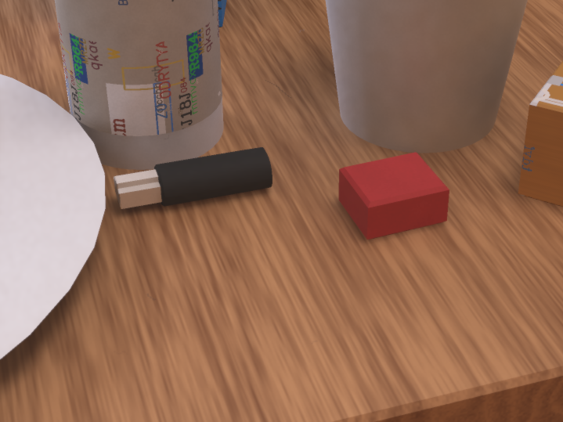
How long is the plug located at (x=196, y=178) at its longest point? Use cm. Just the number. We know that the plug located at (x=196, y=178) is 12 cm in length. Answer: 12
